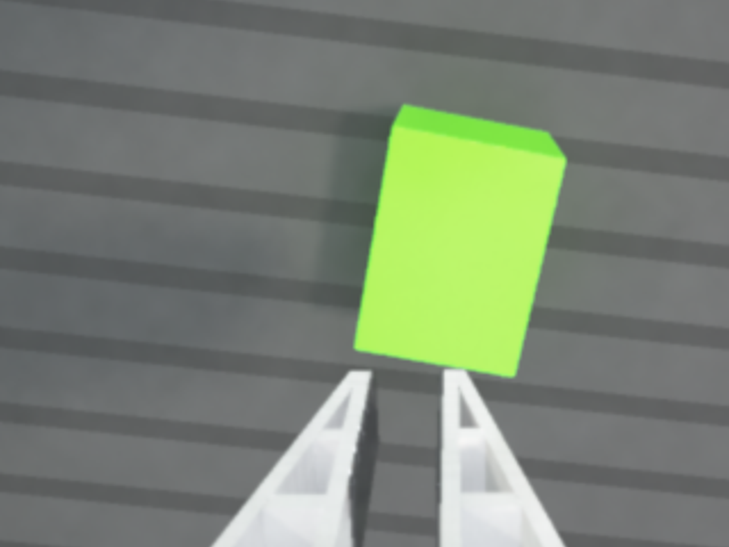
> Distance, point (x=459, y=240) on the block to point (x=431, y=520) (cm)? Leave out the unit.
16.1
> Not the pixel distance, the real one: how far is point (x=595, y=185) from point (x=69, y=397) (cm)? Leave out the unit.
24.5
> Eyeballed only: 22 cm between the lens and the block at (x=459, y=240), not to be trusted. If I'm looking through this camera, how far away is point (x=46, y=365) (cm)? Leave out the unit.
33.5
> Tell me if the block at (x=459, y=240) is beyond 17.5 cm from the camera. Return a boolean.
True
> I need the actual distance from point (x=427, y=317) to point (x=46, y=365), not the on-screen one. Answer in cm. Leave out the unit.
18
